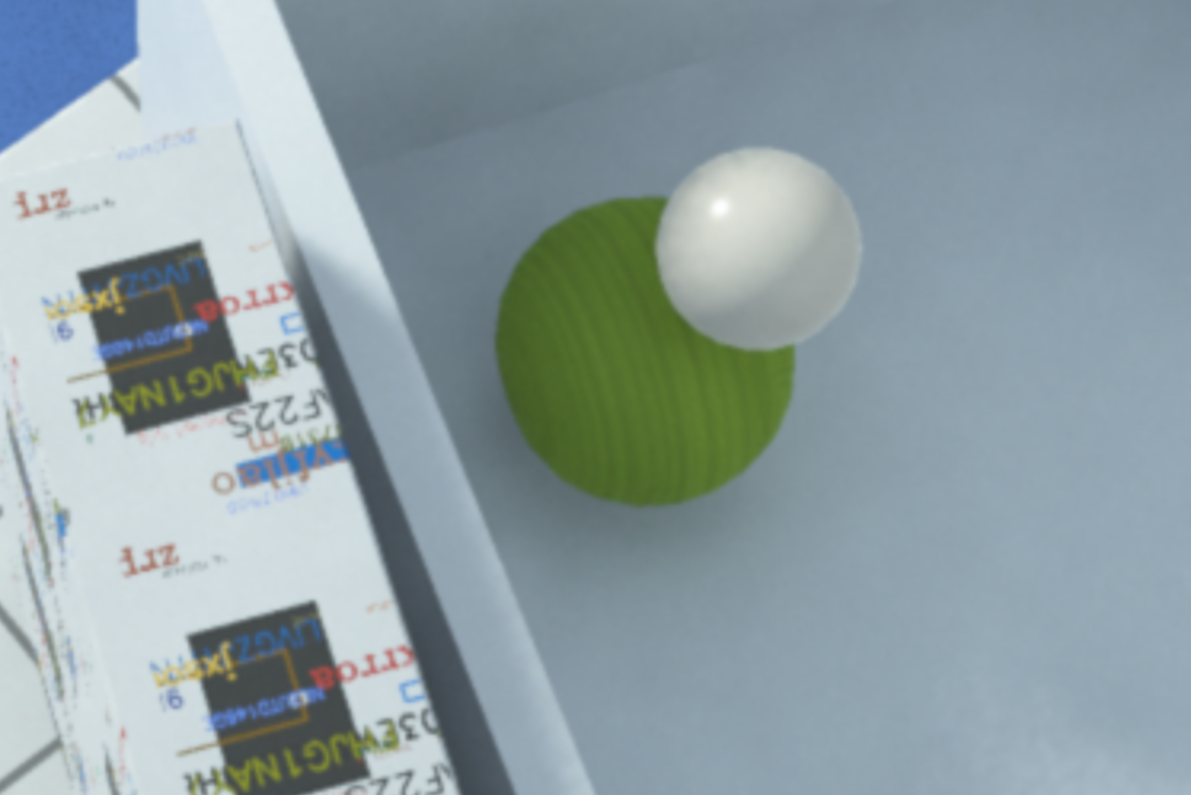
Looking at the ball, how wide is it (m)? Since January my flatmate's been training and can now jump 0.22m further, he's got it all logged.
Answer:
0.042
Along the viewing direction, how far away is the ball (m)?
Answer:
0.778
